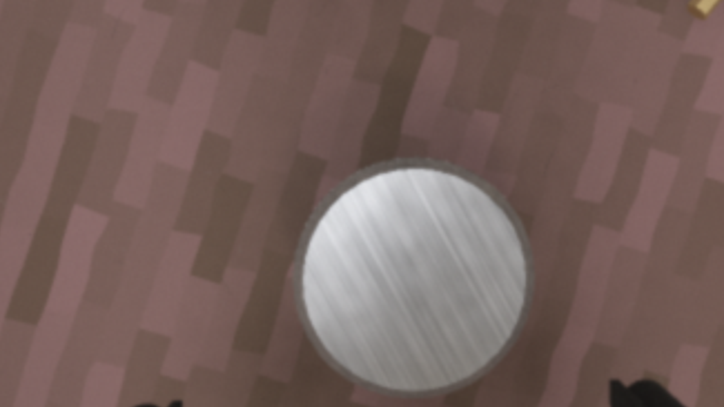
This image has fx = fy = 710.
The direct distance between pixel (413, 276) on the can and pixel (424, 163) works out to 39 mm.
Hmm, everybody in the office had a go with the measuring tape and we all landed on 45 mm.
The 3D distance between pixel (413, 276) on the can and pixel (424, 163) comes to 45 mm.
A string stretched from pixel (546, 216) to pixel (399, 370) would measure 97 mm.
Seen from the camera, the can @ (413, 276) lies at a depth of 279 mm.
